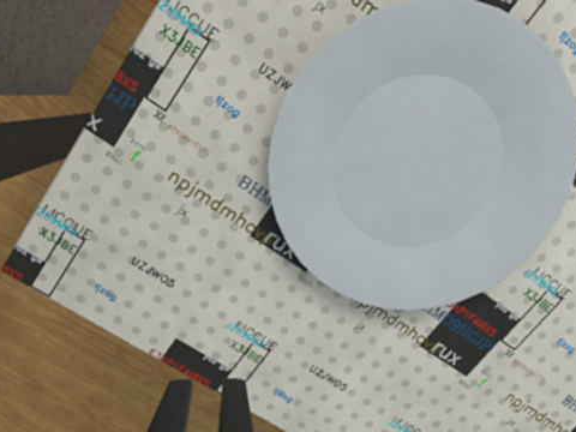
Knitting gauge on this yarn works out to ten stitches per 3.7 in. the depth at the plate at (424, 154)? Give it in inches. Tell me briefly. 14.5 in from the camera.
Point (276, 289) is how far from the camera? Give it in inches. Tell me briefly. Depth: 15.4 in.
